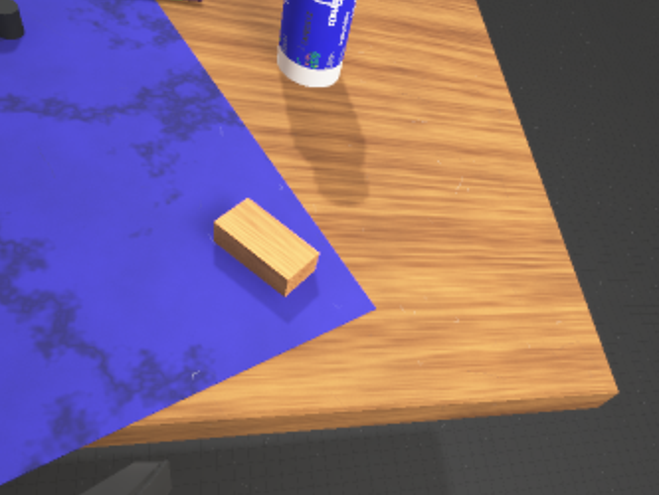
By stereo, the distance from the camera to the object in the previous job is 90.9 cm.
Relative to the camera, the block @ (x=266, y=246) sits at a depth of 34.1 cm.
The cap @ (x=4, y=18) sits 41.1 cm from the camera.
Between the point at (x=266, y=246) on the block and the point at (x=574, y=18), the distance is 239.6 cm.
